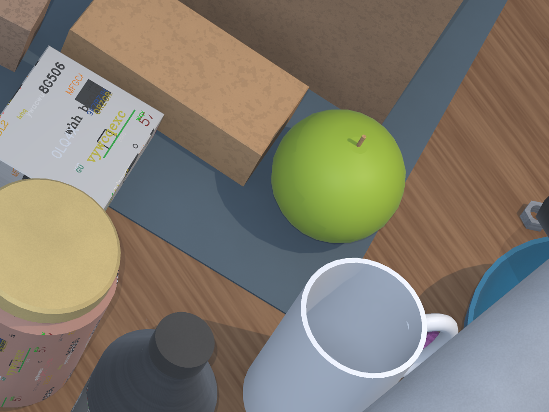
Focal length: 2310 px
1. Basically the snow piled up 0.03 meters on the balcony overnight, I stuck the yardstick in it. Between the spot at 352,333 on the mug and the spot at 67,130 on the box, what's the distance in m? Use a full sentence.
The straight-line distance between the spot at 352,333 on the mug and the spot at 67,130 on the box is 0.202 m.
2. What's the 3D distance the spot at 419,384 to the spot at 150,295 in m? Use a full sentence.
Measured in 3D, the distance from the spot at 419,384 to the spot at 150,295 is 0.521 m.
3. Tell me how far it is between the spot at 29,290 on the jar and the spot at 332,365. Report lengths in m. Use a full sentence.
From the spot at 29,290 on the jar to the spot at 332,365 it is 0.167 m.
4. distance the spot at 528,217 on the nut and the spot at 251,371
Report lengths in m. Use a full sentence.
As the crow flies, the spot at 528,217 on the nut to the spot at 251,371 is 0.226 m.
